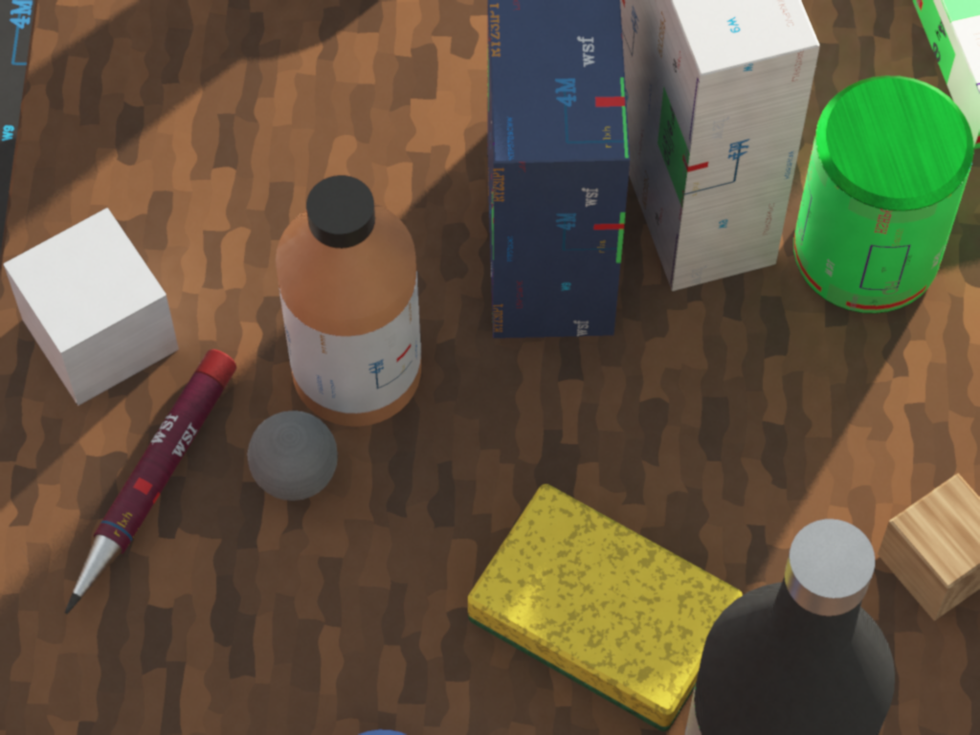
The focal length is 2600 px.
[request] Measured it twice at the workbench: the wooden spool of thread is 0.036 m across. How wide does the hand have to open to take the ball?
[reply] 0.042 m
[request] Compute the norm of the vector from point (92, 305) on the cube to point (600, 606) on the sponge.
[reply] 0.28 m
